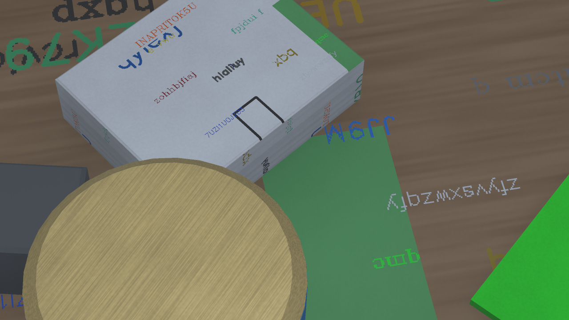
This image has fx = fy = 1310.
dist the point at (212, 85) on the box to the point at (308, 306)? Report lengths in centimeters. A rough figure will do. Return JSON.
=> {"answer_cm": 9}
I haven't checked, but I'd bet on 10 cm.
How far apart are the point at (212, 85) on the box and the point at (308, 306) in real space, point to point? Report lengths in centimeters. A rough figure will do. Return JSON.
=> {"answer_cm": 9}
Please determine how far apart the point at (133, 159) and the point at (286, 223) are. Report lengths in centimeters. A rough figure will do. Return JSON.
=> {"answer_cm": 12}
